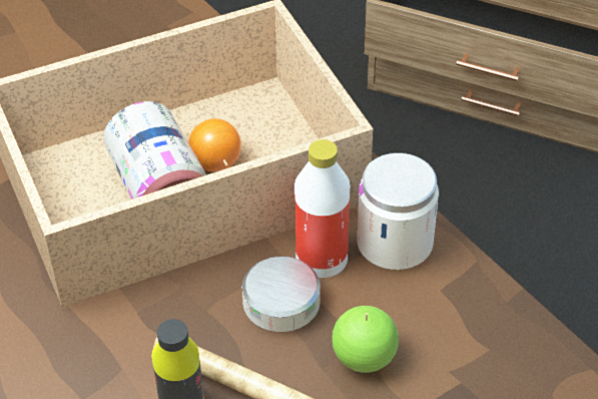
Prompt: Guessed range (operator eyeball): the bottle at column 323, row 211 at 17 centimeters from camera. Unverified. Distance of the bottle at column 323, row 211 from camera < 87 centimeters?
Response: no

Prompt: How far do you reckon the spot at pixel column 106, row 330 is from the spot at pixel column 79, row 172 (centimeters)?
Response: 24 centimeters

